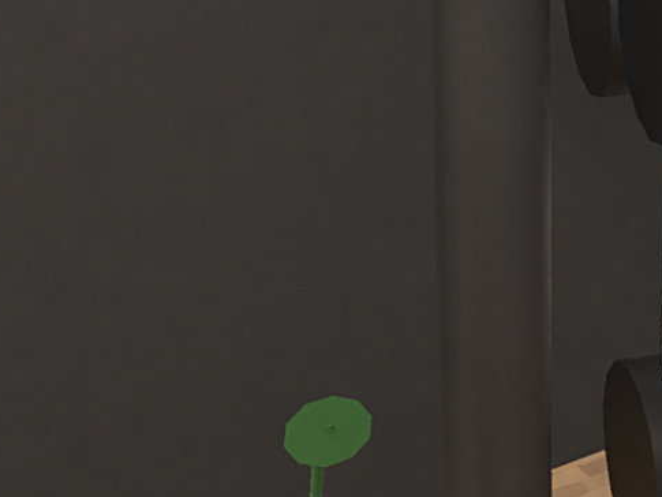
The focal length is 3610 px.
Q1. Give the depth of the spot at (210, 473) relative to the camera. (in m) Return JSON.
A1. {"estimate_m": 2.09}

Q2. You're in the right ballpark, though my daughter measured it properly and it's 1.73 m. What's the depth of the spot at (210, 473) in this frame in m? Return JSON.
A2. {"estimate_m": 1.73}

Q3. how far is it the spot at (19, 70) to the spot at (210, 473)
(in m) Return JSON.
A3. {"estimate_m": 0.26}

